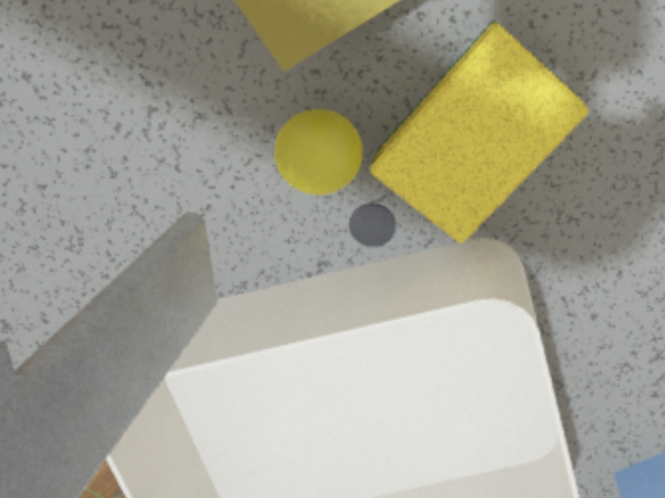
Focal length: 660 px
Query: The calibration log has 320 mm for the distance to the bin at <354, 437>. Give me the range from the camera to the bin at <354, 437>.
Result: That's 320 mm.
